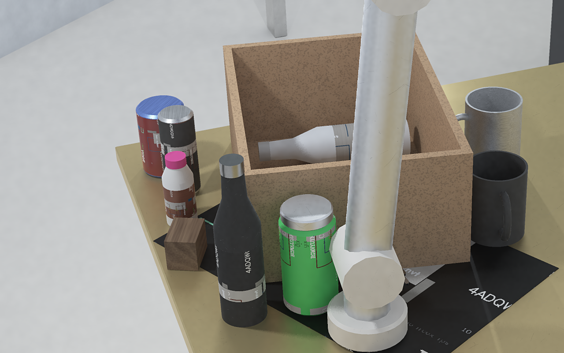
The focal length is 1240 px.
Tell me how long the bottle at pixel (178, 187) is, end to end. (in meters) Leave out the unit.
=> 0.1
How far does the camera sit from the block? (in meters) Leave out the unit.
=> 1.69
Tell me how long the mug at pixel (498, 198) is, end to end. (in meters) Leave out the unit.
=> 0.13
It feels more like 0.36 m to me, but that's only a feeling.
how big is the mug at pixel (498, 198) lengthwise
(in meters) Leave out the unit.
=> 0.13
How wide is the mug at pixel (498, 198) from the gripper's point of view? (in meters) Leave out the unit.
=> 0.07
